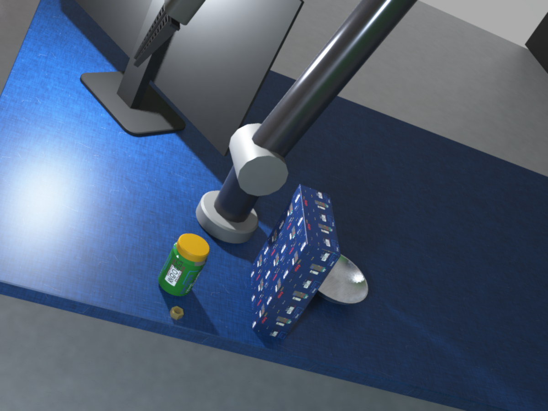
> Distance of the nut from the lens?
1.26 meters
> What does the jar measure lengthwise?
0.11 meters
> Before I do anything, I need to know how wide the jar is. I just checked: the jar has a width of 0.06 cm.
About 0.06 meters, going by the photo. Is 0.06 cm a typo?
